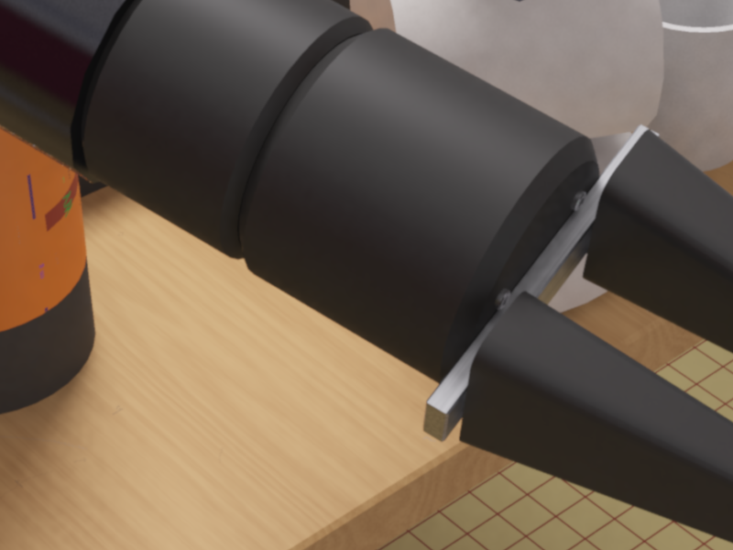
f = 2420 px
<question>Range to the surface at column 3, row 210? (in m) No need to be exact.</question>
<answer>0.85</answer>
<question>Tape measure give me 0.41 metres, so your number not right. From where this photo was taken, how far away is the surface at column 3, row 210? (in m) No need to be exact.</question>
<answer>0.41</answer>
